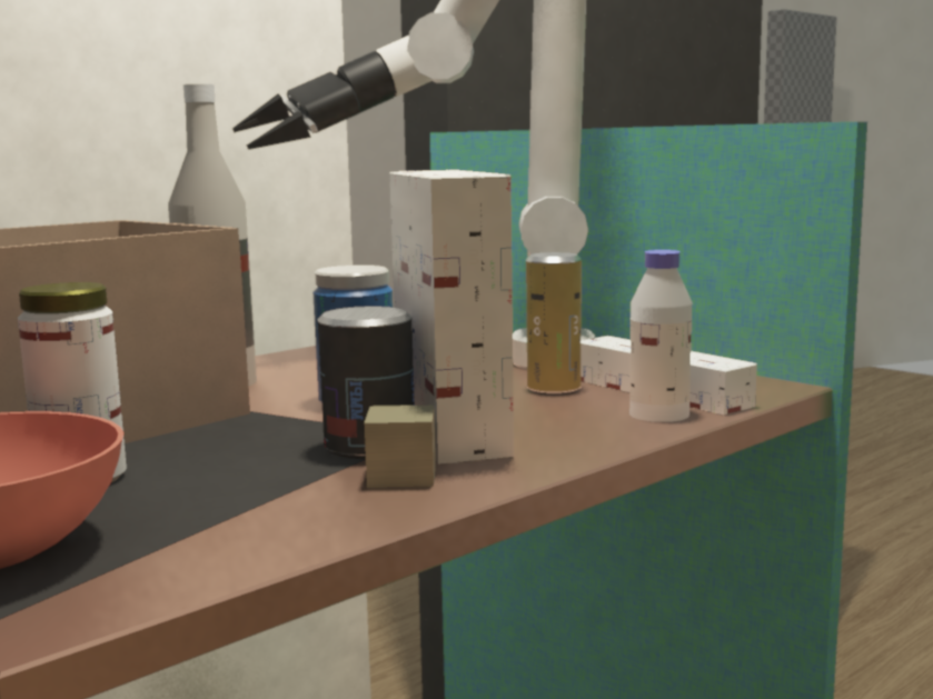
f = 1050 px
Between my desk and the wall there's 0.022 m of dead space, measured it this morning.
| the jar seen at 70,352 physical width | 0.06 m |
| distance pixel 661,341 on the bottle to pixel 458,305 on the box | 0.21 m |
